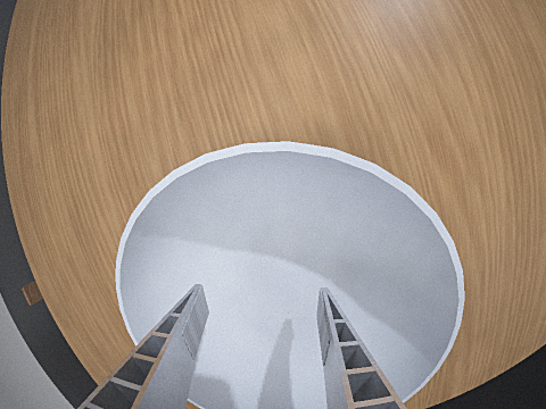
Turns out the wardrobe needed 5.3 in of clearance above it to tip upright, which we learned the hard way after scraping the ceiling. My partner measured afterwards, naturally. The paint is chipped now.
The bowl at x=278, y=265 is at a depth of 5 in.
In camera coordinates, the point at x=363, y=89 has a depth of 4.3 in.
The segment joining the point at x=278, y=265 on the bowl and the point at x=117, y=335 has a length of 6.8 in.
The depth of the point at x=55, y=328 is 59.9 in.
